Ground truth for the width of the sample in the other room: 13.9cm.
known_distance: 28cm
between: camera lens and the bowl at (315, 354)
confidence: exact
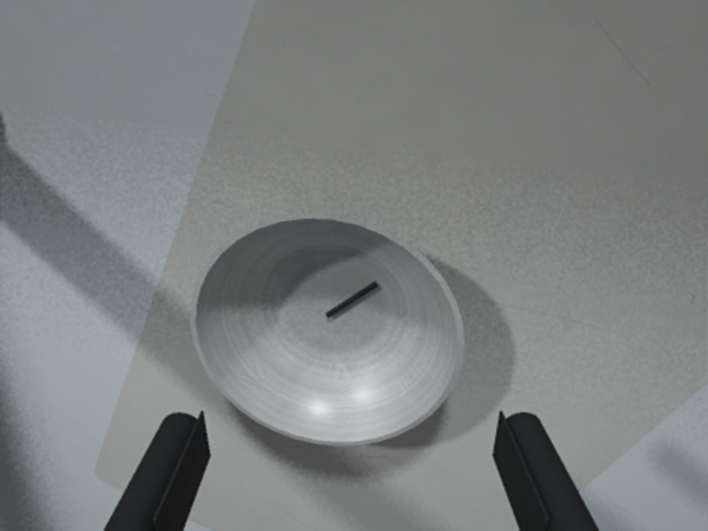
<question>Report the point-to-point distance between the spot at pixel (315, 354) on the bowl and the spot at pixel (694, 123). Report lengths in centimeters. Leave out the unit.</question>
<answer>22.6</answer>
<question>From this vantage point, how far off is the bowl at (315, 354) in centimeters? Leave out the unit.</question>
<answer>28</answer>
